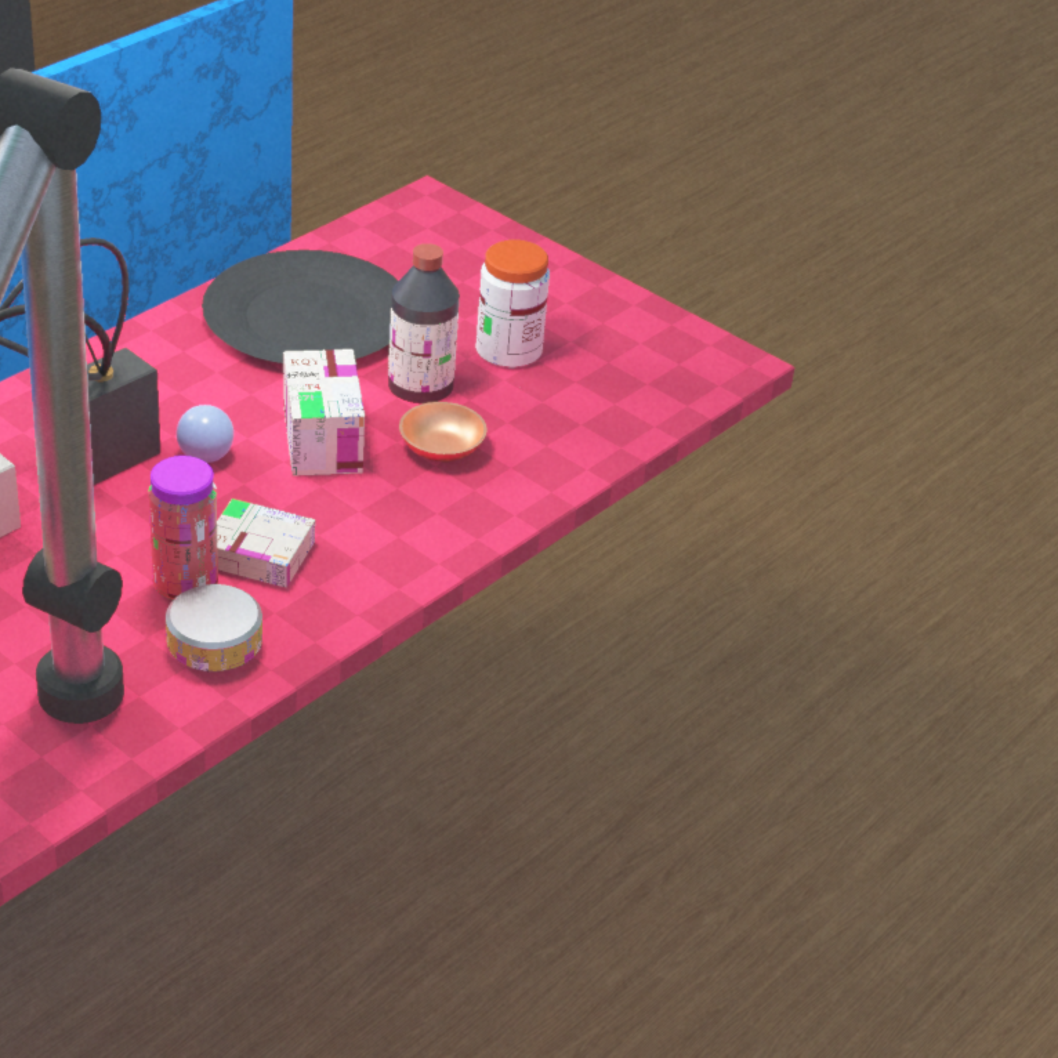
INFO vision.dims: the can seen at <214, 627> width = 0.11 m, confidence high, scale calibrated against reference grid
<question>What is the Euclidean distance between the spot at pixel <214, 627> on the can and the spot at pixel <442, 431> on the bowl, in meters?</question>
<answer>0.53 m</answer>
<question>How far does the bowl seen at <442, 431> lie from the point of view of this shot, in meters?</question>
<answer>2.79 m</answer>
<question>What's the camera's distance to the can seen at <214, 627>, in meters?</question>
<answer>2.42 m</answer>
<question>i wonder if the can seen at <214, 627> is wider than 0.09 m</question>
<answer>yes</answer>
